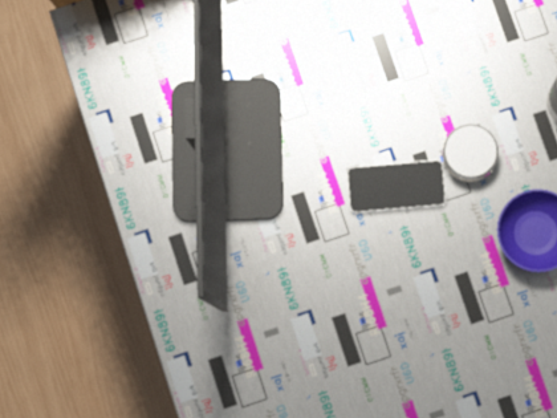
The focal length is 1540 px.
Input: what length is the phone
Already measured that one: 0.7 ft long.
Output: 0.7 ft
